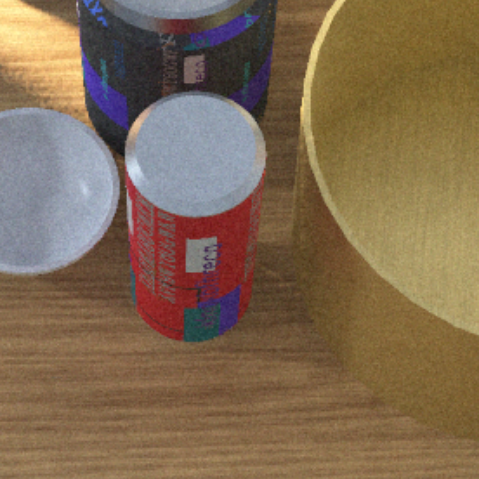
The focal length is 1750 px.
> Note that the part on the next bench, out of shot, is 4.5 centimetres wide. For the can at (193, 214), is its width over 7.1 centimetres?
No.
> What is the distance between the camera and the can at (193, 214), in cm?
Its depth is about 64.3 centimetres.
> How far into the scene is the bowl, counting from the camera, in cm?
That's 78.8 centimetres.
